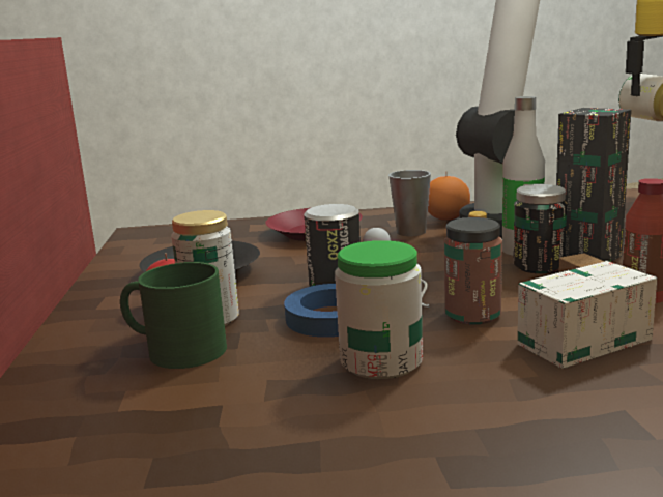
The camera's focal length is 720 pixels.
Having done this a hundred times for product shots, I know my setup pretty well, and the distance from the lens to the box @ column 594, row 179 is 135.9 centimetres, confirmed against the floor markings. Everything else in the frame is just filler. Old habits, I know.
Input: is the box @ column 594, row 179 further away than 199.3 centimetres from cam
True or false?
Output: False
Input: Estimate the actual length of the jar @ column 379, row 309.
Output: ~19.5 centimetres
